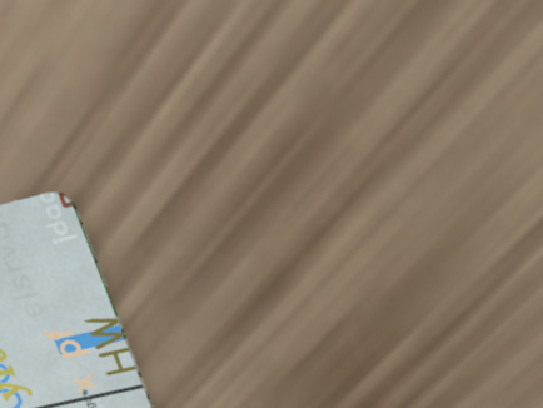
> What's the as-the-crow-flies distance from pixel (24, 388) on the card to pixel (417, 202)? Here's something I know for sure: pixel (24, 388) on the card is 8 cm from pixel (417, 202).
Straight line: 8 cm.
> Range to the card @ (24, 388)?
10.7 cm.
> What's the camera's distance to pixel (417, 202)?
It's 9.3 cm away.
